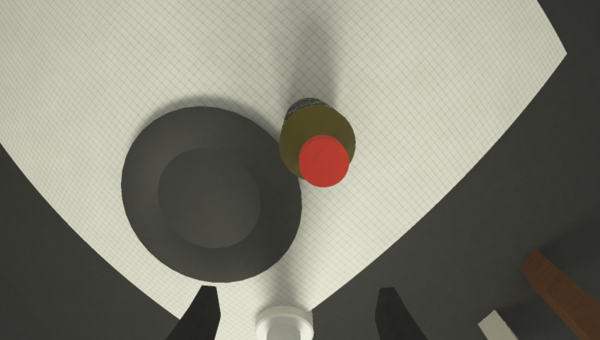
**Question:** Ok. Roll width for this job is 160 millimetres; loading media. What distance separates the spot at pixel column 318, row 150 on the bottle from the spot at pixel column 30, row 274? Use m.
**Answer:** 2.157 m or so.

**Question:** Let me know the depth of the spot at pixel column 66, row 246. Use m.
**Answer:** I'd estimate 1.251 m.

